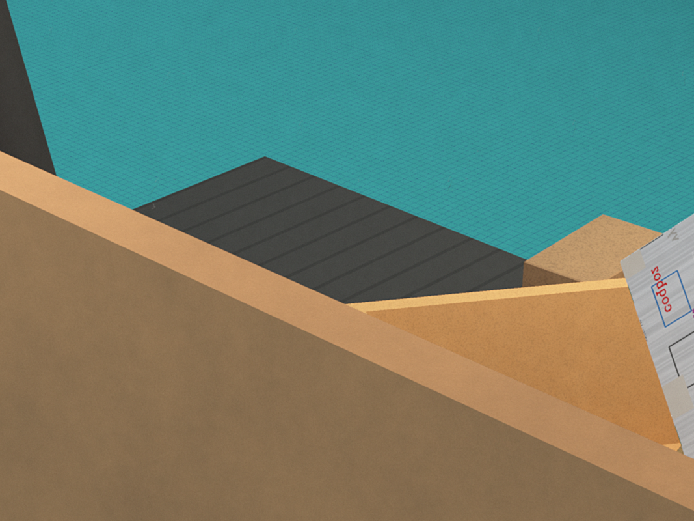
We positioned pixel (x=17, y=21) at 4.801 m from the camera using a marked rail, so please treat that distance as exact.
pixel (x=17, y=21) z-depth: 4.801 m
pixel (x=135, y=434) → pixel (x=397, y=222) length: 1.171 m
